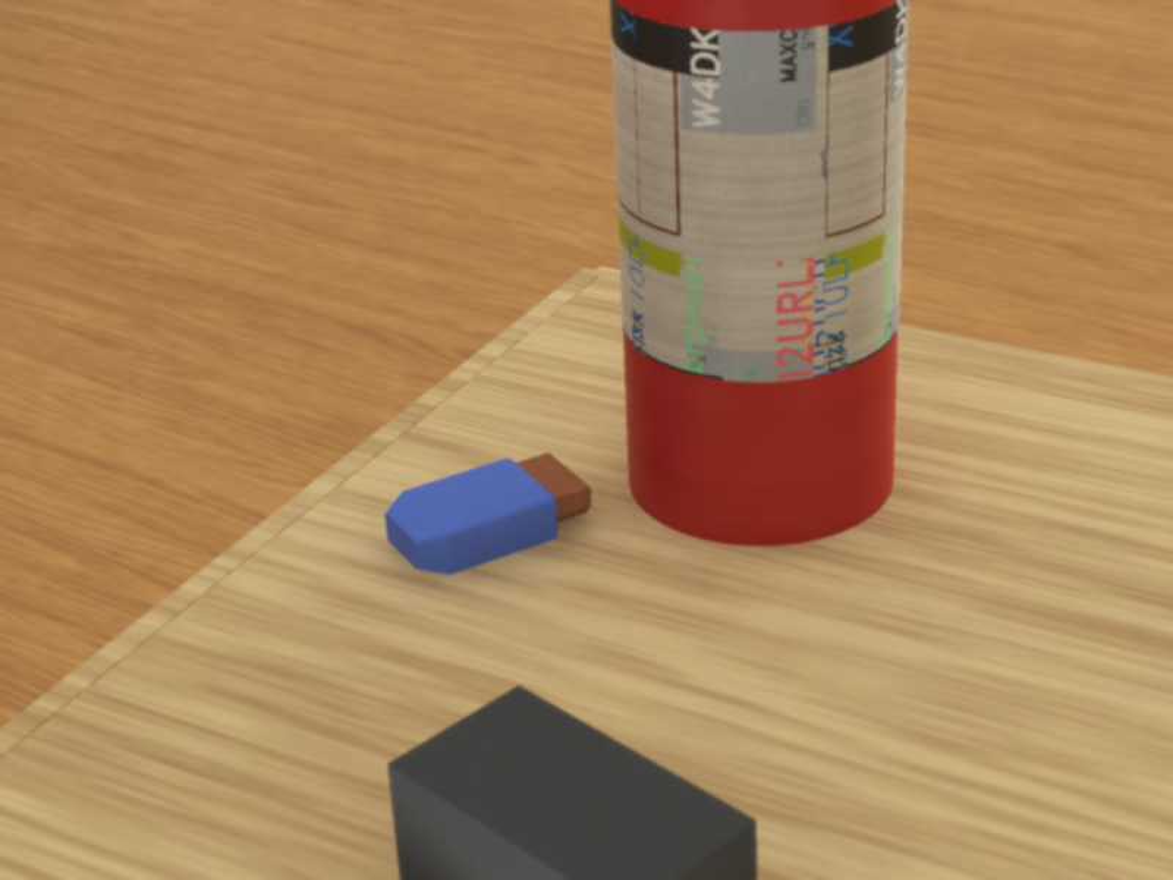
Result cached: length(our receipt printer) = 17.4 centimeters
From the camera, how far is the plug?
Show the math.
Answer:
True span ≈ 4.4 cm
Opposite edges: (390, 543), (583, 482)
Apparent span = √((583 − 390)² + (543 − 482)²) = 202 px
Focal length ≈ 2200 px
Depth = focal length × true span / apparent span = 2200 × 4.4 / 202 = 47.9 cm
